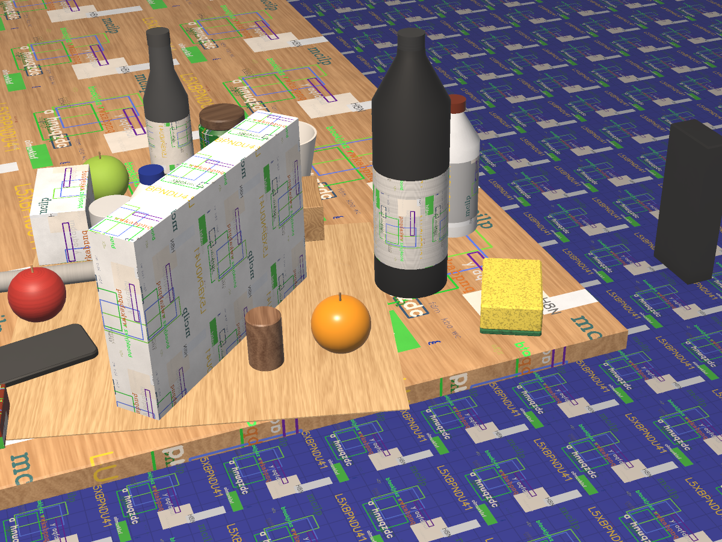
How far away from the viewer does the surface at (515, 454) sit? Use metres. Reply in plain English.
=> Its depth is about 2.48 metres.
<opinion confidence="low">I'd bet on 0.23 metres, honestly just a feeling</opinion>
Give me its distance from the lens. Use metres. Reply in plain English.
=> The surface at (515, 454) sits about 2.48 metres away.
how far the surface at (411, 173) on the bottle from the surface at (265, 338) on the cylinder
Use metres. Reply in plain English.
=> Estimated: 0.24 metres.
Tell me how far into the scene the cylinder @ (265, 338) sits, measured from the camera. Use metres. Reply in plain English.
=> Approximately 1.22 metres.
